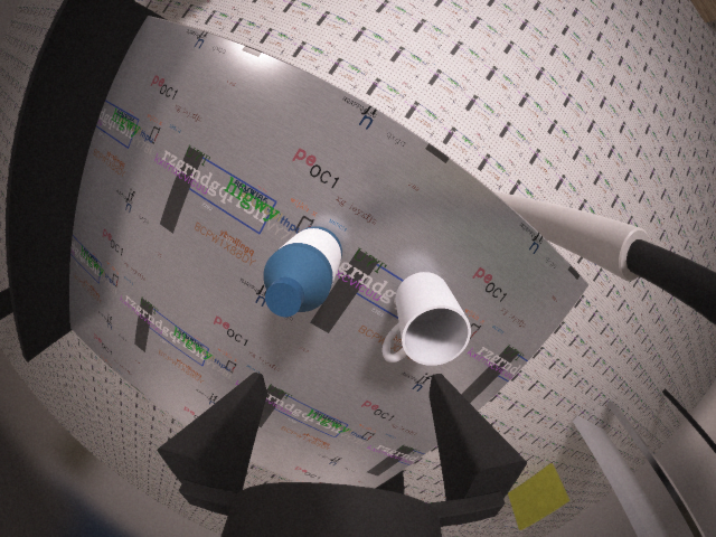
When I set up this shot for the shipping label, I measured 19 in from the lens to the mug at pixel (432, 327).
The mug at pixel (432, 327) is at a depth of 19 in.
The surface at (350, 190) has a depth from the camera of 17.6 in.
